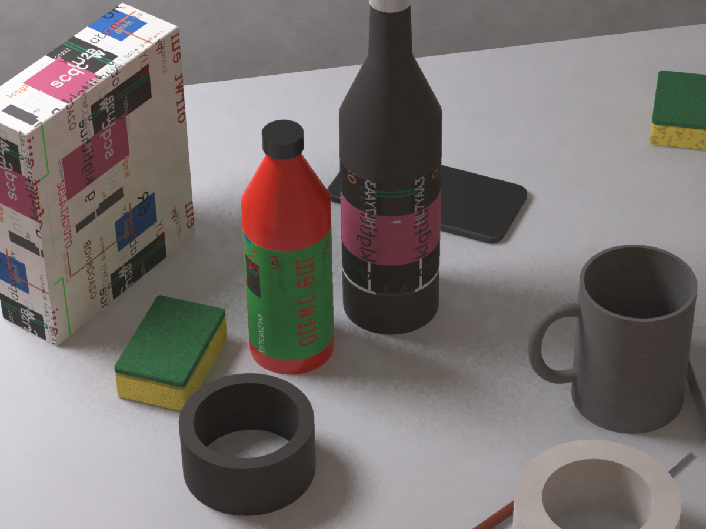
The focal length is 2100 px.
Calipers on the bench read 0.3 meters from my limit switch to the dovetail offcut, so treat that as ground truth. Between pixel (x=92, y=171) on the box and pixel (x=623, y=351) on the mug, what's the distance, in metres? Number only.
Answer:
0.42
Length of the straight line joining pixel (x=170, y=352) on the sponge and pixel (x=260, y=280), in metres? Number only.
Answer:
0.09
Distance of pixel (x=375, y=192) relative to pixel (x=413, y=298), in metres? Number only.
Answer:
0.11
